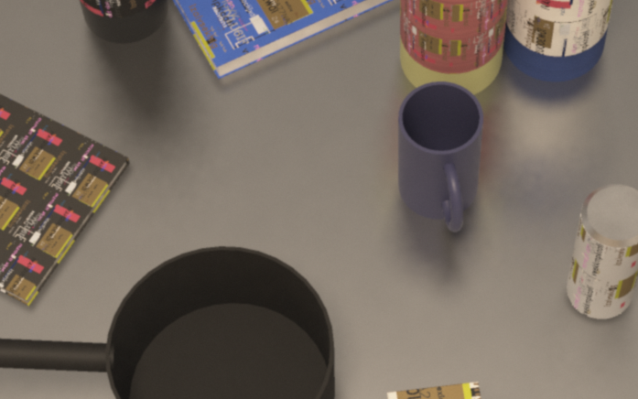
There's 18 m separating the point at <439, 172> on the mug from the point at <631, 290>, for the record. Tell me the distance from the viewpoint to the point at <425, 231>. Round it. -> 145 centimetres
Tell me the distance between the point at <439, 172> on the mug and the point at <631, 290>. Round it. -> It looks closer to 18 centimetres, so I'd double-check that 18 m.
